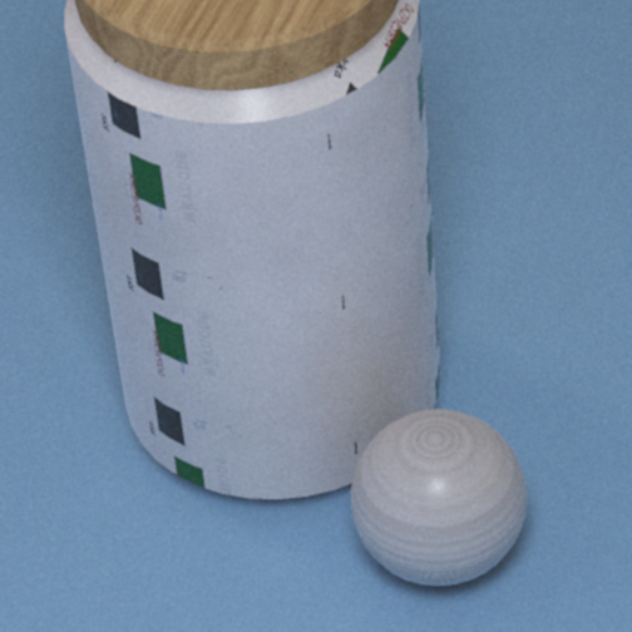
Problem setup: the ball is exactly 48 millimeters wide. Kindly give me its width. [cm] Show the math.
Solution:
True size = 4.8 cm (your figure)
No estimate is needed, so the answer is 4.8 cm.
